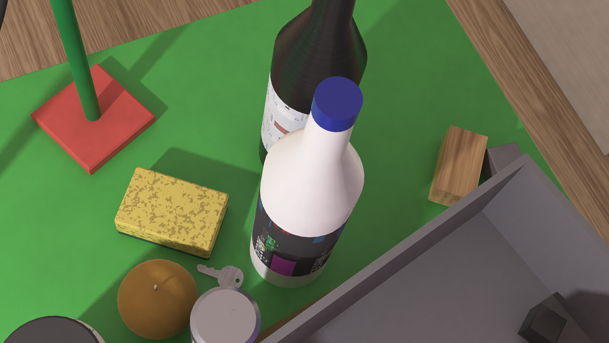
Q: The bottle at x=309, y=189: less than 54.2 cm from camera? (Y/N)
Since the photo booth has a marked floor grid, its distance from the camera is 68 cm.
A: N
